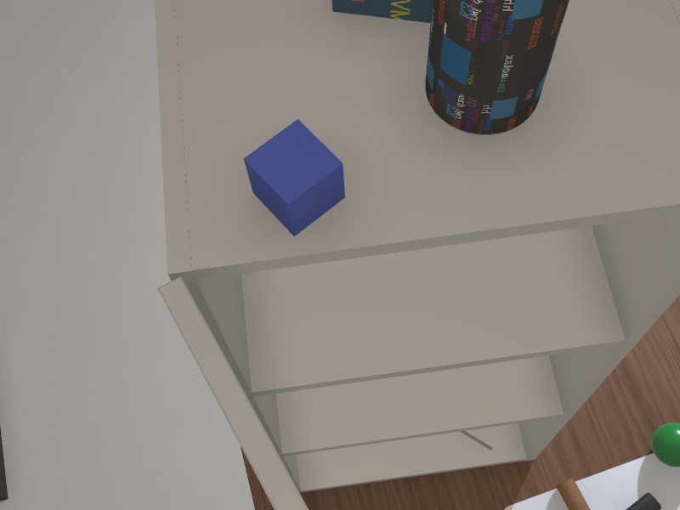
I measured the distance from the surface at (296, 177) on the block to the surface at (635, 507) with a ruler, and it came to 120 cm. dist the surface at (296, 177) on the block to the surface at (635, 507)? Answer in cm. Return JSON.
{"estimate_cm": 120}
